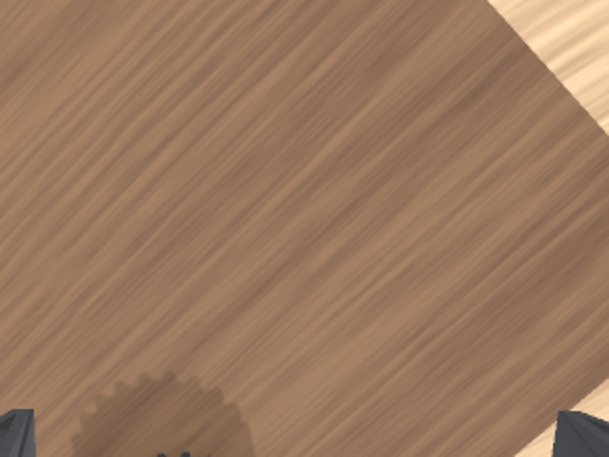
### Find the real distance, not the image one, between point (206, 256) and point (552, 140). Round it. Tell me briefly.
About 7cm apart.

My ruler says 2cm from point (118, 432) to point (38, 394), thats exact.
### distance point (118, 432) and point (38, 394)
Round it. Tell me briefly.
It's 2cm, as stated.

